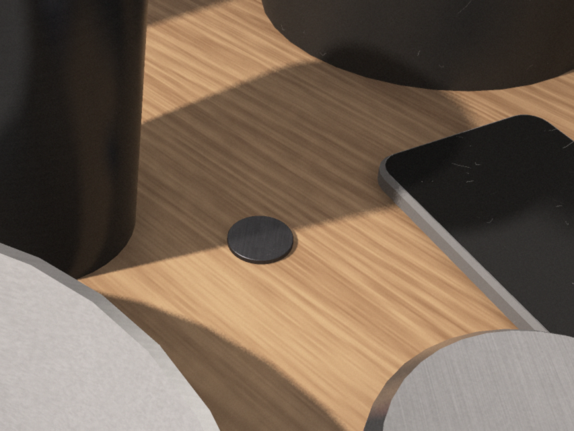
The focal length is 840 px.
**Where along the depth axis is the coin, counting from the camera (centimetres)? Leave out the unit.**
27.6

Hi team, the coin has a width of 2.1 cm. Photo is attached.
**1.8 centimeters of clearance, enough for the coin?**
no

